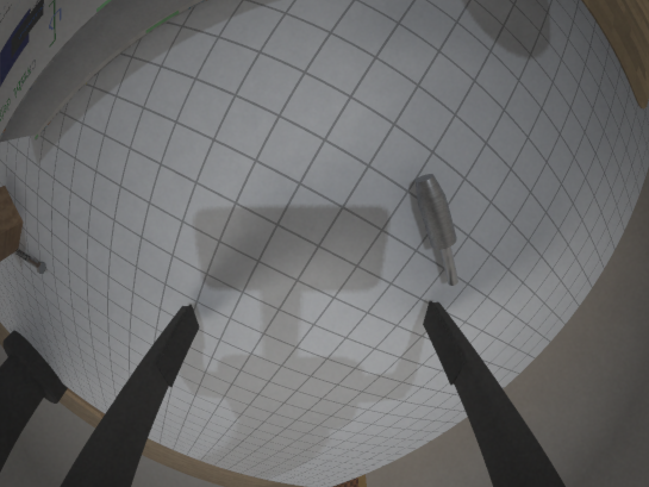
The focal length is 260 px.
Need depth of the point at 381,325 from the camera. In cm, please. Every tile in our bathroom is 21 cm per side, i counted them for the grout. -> 9.7
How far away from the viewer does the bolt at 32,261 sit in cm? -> 7.8
